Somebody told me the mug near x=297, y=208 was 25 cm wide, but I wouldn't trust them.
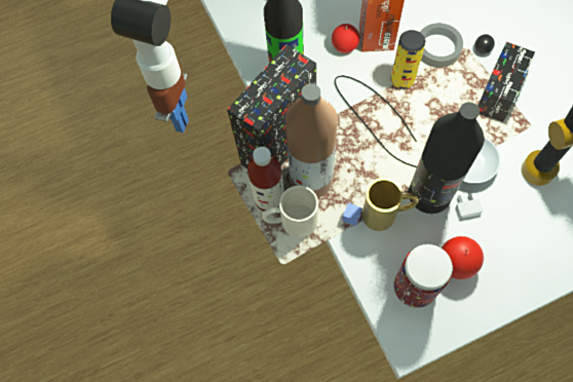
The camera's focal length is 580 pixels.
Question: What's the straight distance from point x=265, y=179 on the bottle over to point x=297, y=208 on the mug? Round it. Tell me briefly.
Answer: roughly 15 cm

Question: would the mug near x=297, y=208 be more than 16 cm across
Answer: no

